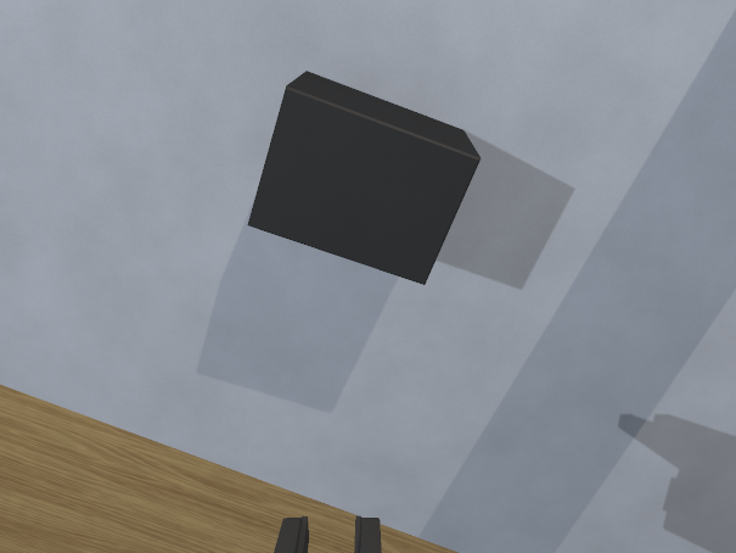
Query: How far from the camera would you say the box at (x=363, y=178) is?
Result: That's 19.8 centimeters.
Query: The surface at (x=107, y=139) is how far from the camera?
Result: Estimated at 24.8 centimeters.
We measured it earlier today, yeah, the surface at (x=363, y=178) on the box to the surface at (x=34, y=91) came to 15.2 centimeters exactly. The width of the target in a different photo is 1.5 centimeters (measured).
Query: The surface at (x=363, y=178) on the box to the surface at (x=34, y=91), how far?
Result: That's given as 15.2 centimeters.
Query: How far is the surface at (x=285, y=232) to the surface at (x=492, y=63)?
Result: Straight line: 10.9 centimeters.
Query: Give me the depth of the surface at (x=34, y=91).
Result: 24.1 centimeters.
